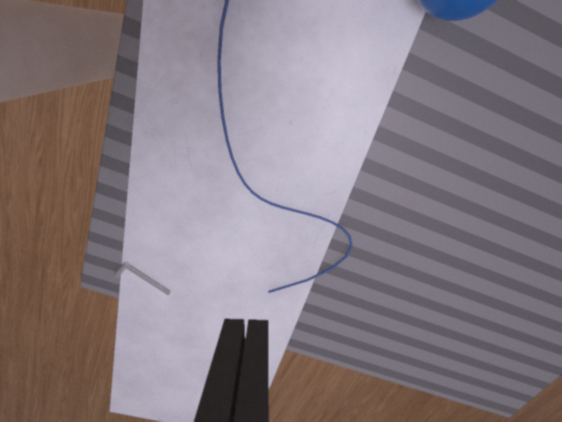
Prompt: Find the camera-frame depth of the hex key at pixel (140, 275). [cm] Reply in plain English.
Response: Measured from the camera, the hex key at pixel (140, 275) is 38.3 centimetres away.

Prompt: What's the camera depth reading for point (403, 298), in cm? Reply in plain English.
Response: Point (403, 298) is at a depth of 39.6 centimetres.

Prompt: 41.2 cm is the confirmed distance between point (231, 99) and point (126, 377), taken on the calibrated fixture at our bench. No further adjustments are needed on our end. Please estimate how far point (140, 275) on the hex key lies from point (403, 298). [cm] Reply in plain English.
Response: From point (140, 275) on the hex key to point (403, 298) it is 30.5 centimetres.

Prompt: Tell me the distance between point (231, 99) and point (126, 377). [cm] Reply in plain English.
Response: Measured point to point, point (231, 99) and point (126, 377) are 41.2 centimetres apart.

